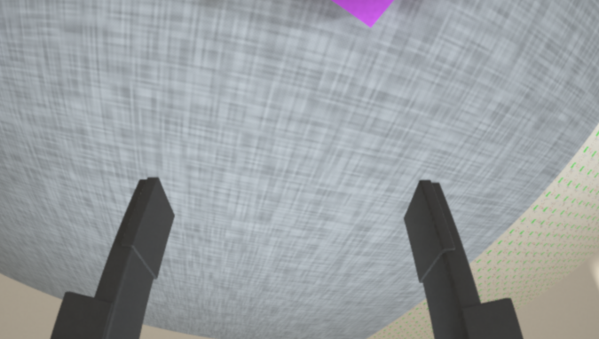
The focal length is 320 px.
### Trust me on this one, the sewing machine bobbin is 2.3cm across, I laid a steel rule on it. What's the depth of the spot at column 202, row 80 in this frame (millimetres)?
I'd say 251 millimetres.

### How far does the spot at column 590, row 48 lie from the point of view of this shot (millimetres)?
About 212 millimetres.

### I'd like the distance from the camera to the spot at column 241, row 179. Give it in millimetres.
Looks like 334 millimetres.

